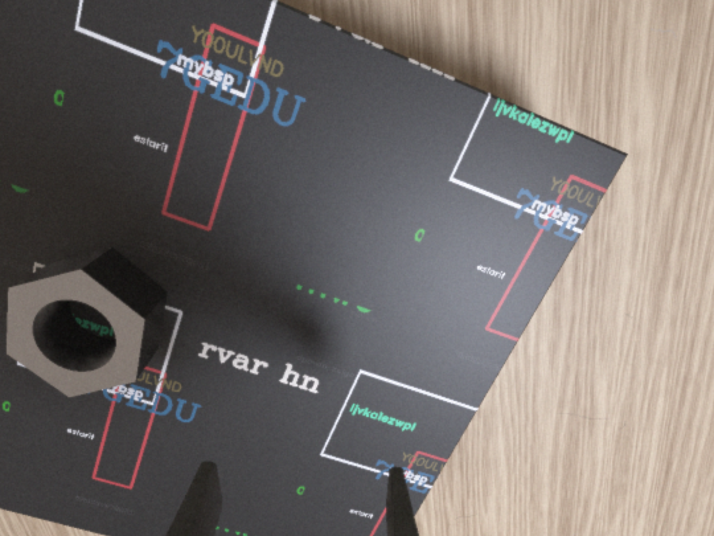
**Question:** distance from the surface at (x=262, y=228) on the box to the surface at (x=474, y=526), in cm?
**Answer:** 19.2 cm.

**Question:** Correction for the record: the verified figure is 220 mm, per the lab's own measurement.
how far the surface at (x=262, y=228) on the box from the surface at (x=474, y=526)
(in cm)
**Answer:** 22 cm.

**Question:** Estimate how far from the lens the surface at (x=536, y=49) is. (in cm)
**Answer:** 17.8 cm.

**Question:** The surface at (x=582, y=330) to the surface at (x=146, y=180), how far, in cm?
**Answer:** 19.6 cm.

